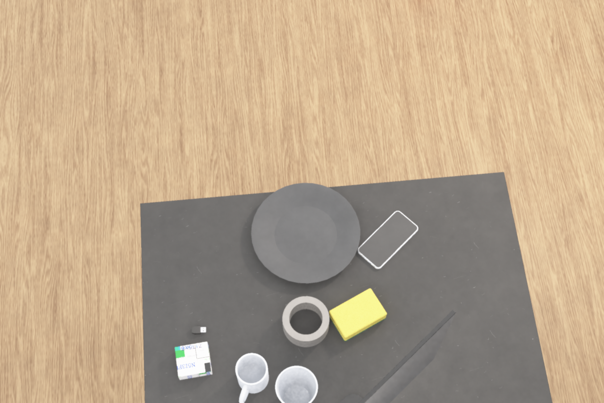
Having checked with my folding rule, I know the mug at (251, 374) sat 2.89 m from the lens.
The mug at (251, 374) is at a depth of 2.89 m.
